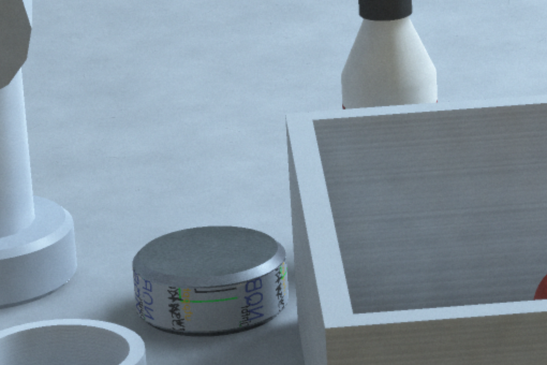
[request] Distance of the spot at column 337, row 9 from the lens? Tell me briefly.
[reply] Approximately 2.27 m.
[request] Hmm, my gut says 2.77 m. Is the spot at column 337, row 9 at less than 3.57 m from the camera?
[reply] yes
